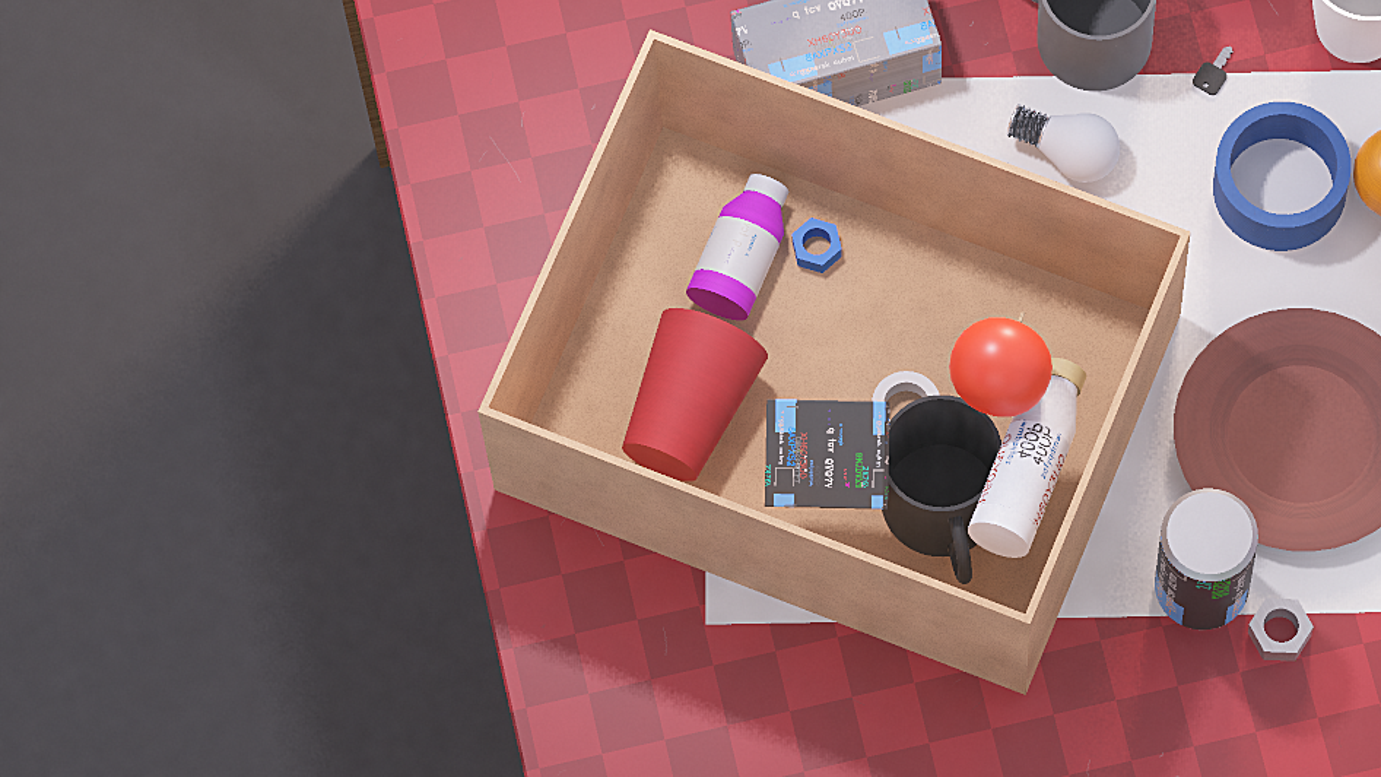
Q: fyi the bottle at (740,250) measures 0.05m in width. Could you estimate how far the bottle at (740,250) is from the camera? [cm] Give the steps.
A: Real size = 5.0 cm (given)
Edges: (711, 232), (773, 259)
Apparent size = sqrt((773 - 711)^2 + (259 - 232)^2) = 68 px
Focal length ≈ 6040 px
Depth = focal length * real size / apparent size = 6040 * 5.0 / 68 = 444.1 cm
